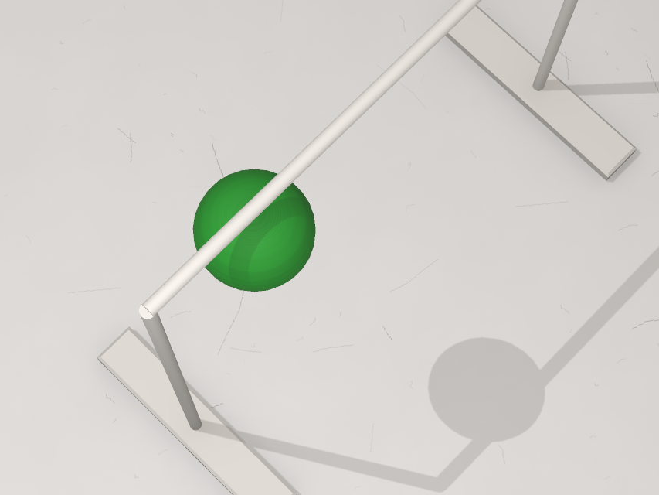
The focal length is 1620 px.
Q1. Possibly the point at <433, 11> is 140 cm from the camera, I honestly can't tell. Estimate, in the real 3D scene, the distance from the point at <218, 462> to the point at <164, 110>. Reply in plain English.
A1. They're about 25.4 cm apart.

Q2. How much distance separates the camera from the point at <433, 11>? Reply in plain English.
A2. Approximately 117 cm.

